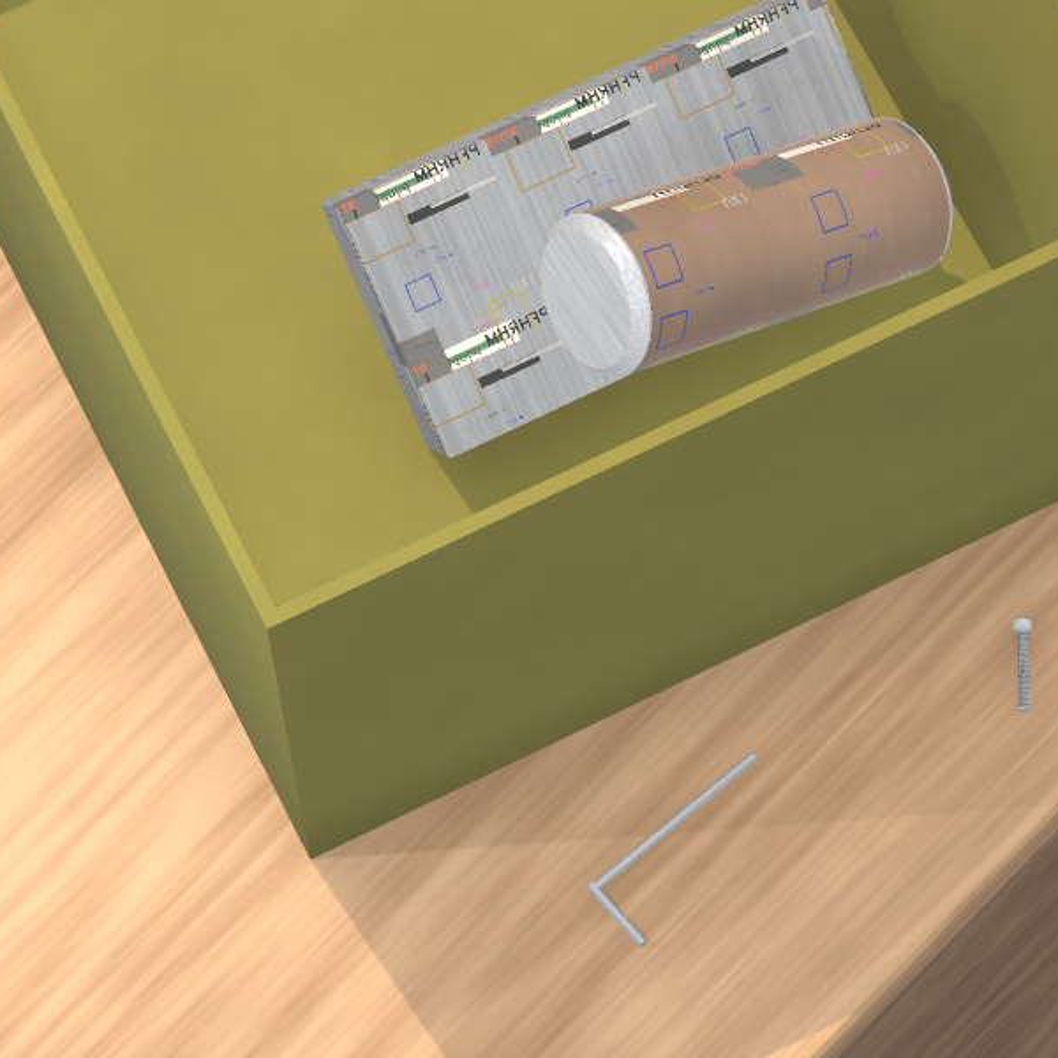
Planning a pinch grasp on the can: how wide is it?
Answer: About 0.05 m
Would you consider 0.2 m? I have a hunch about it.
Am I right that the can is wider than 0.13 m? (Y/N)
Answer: N
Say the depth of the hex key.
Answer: About 1.58 m
